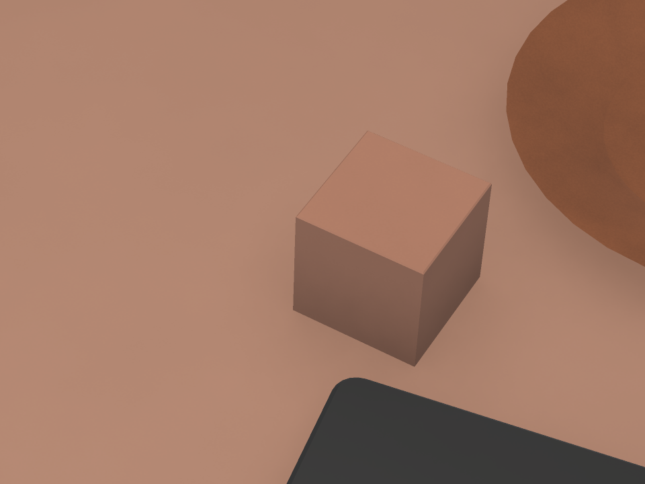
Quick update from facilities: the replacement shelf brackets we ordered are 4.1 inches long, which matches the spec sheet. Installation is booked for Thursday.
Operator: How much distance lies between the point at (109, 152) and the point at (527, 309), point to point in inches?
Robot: approx 6.9 inches
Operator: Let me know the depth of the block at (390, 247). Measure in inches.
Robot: 27.7 inches from the camera.
